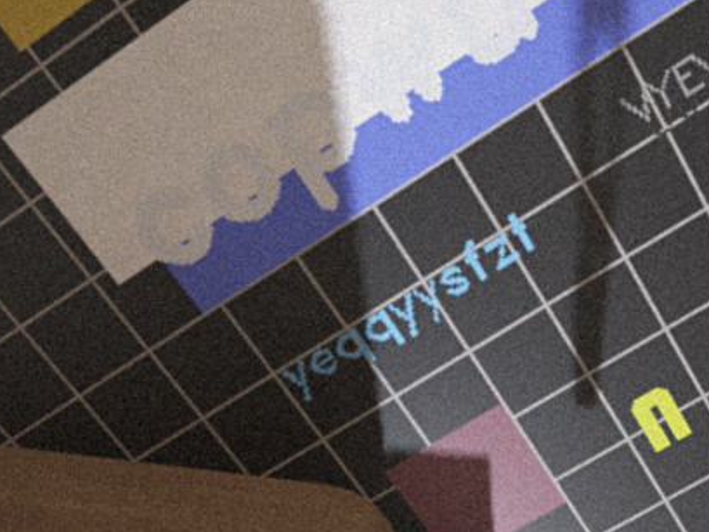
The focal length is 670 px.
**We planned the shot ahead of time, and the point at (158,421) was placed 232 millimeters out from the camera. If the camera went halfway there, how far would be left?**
116 millimeters

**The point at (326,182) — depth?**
211 millimeters

